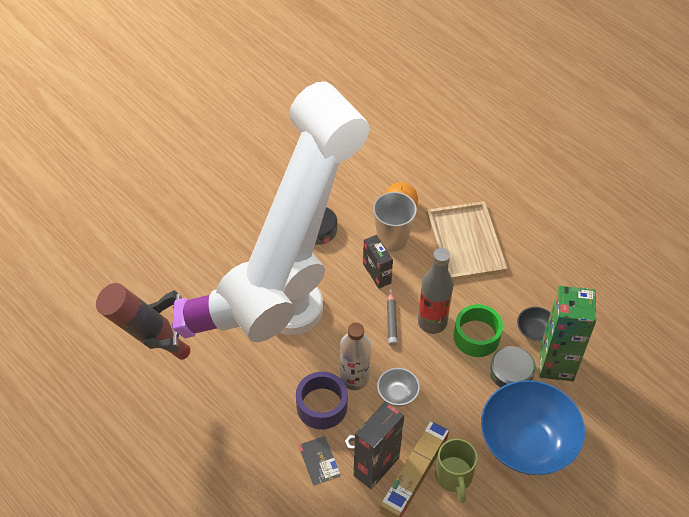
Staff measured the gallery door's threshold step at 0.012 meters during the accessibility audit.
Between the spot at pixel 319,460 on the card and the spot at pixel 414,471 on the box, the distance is 0.18 meters.
